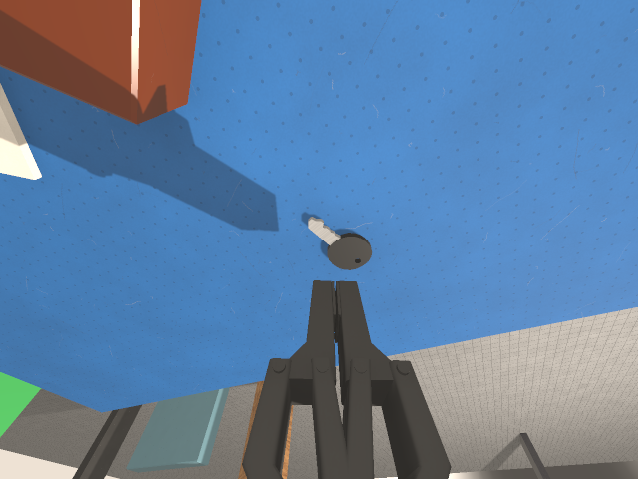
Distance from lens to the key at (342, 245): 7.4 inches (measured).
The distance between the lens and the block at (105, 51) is 3.3 inches.
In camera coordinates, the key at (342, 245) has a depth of 7.4 inches.
